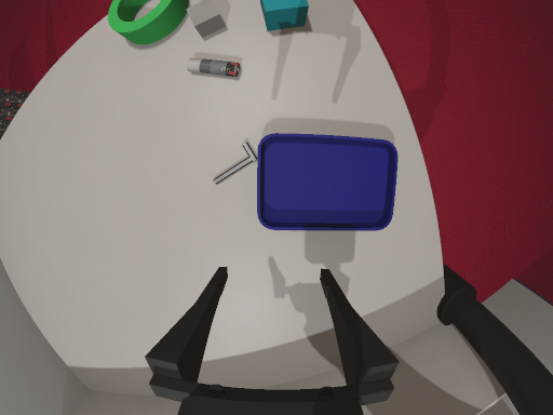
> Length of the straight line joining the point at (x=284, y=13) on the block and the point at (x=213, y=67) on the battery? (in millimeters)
107 mm
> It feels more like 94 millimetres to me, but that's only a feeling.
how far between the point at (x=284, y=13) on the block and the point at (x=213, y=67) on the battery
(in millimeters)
107 mm
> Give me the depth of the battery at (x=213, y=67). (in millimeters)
244 mm
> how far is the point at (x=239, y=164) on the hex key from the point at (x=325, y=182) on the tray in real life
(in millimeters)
108 mm
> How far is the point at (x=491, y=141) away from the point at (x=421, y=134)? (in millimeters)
505 mm
